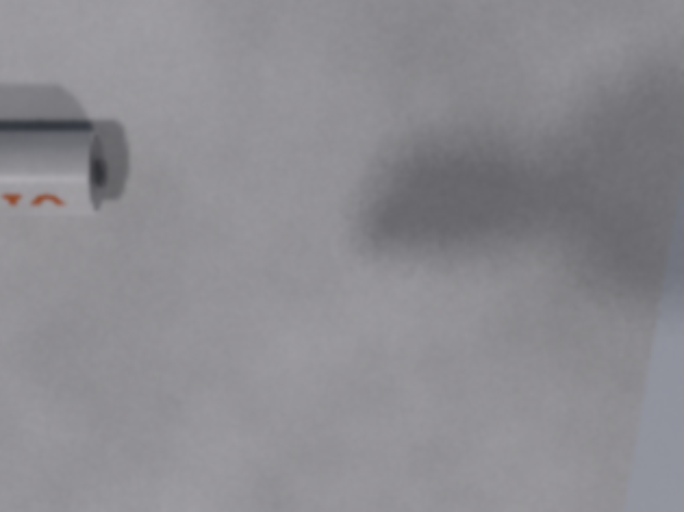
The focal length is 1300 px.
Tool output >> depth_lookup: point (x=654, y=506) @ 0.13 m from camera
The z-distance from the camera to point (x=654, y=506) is 0.13 m.
